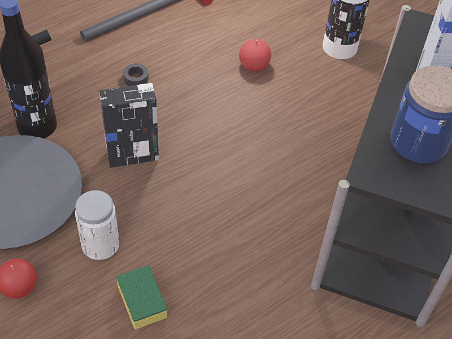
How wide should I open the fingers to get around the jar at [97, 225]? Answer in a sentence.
The width of the jar at [97, 225] is 6.3 centimeters.
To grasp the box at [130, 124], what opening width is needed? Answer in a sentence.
For the box at [130, 124], the width is 9.3 centimeters.
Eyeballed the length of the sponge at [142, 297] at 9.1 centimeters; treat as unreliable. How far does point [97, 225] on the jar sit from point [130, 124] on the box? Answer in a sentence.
Measured point to point, point [130, 124] on the box and point [97, 225] on the jar are 21.1 centimeters apart.
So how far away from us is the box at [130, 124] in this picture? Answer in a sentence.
The distance between the lens and the box at [130, 124] is 130.6 centimeters.
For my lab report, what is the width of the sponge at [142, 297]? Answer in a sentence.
The sponge at [142, 297] has a width of 5.9 centimeters.
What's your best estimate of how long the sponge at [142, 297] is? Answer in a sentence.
The span of the sponge at [142, 297] along its longest direction is 9.2 centimeters.
